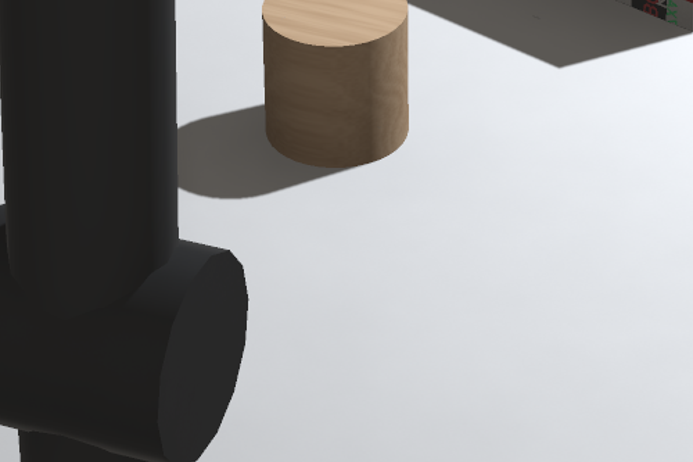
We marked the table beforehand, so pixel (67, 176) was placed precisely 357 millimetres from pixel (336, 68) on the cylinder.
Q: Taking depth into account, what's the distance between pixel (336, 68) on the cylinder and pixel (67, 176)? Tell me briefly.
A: I get 357 millimetres.
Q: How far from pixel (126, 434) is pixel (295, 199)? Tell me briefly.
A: I get 339 millimetres.
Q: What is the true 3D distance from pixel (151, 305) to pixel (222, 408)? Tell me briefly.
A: I get 50 millimetres.
